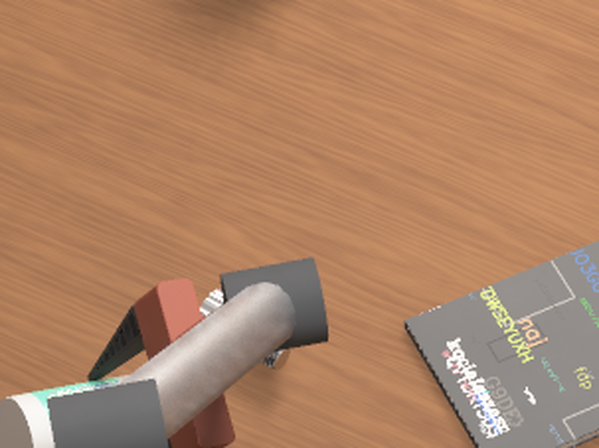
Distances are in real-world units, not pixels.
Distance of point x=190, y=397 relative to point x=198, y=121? 2.3 feet
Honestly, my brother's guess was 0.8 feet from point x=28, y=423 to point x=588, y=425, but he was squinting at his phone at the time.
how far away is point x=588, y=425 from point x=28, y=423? 1.3 feet
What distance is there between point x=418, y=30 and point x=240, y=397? 1.2 feet
